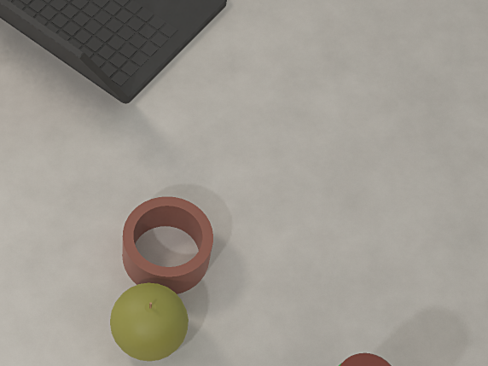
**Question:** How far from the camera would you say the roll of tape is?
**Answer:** 118 cm

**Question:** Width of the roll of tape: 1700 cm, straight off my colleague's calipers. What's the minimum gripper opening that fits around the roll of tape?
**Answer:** I think there's been a mix-up: it looks like 9.7 cm, not 1700 cm.

